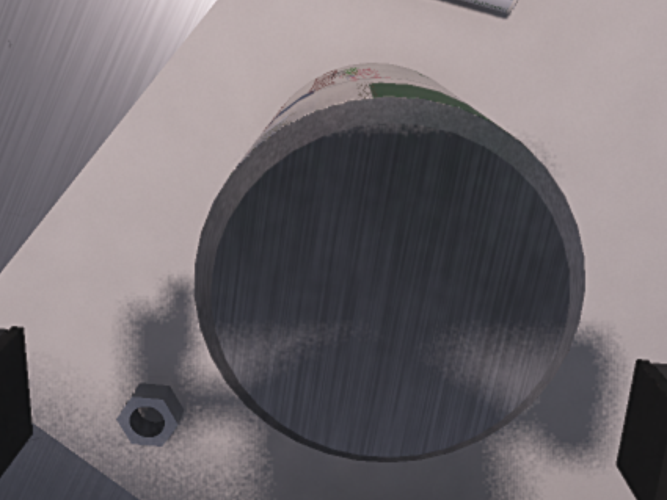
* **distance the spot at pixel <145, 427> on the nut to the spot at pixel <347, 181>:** 17 cm
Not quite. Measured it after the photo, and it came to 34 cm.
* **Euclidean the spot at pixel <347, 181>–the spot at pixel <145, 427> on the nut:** 34 cm
